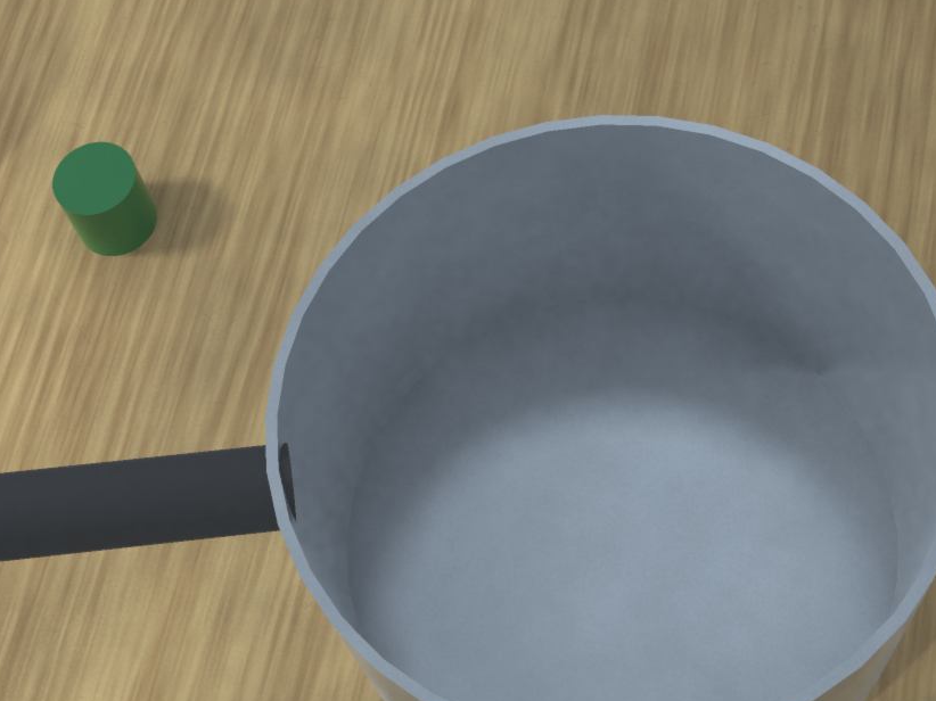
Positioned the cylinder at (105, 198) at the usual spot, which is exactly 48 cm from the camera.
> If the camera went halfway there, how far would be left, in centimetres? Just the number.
24
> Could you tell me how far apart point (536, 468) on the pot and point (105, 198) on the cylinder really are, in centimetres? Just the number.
14.6
